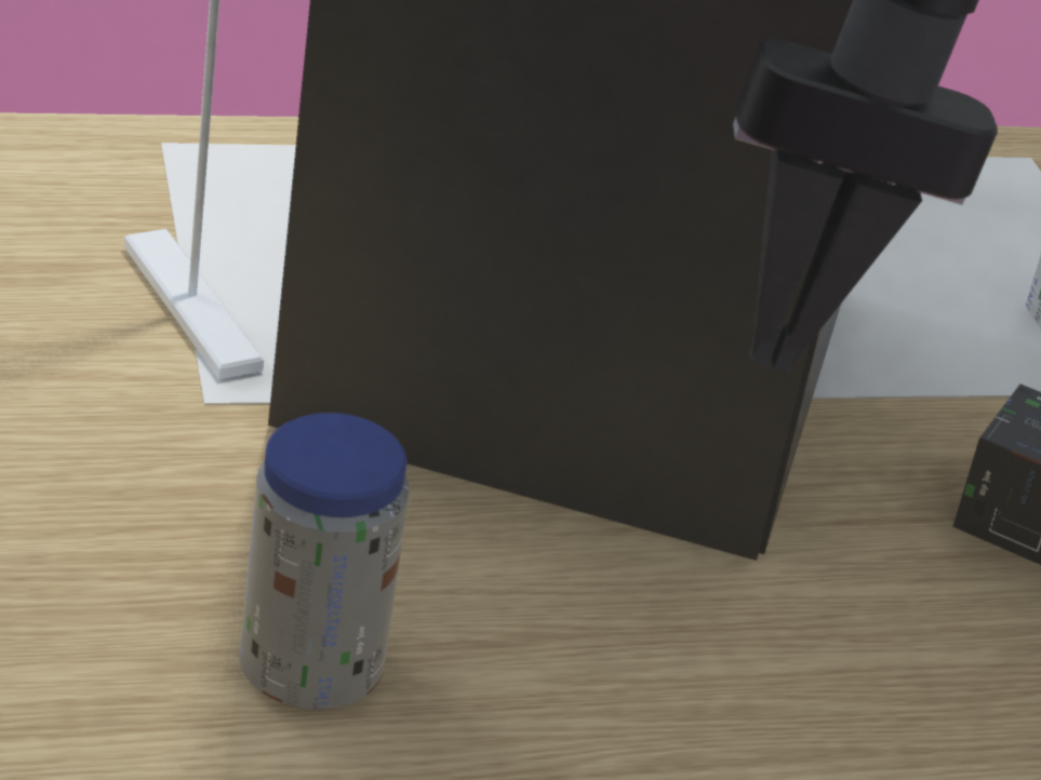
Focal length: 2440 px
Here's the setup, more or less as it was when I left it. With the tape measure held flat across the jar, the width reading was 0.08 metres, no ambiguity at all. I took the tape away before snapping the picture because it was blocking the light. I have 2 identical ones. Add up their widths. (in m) 0.16 metres.
